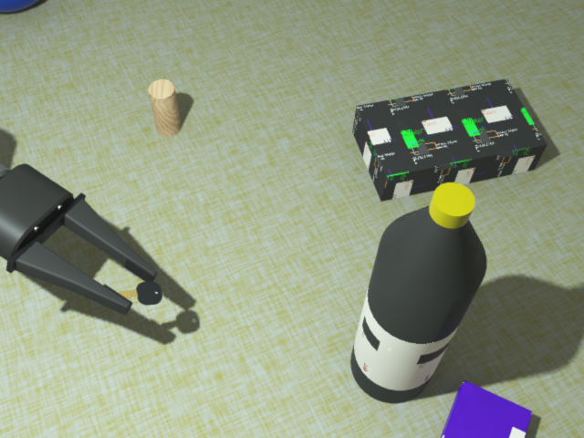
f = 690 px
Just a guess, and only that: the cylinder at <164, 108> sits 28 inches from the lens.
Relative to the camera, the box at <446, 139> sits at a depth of 34 inches.
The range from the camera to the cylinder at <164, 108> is 35 inches.
